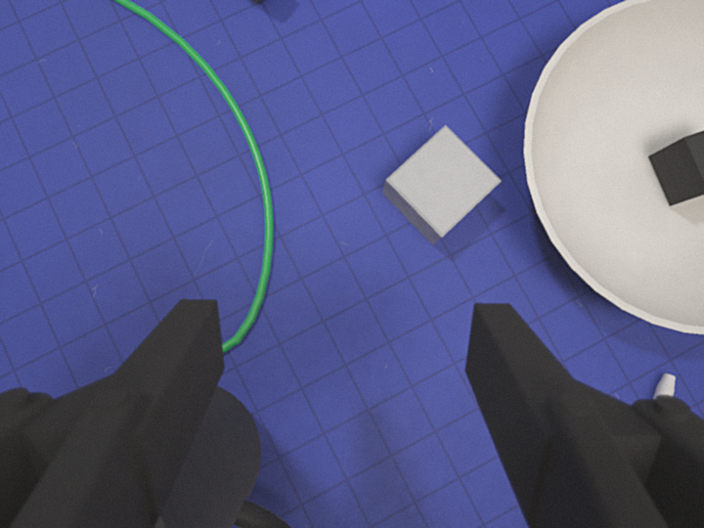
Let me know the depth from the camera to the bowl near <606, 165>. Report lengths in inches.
8.9 inches.
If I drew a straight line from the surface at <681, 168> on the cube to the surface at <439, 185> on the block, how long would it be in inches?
4.5 inches.
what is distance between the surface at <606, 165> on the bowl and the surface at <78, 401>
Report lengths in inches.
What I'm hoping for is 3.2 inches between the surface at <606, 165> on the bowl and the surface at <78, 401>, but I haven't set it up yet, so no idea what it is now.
9.5 inches.
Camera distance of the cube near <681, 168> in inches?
8.2 inches.
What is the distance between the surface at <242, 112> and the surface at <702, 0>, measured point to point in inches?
8.7 inches.
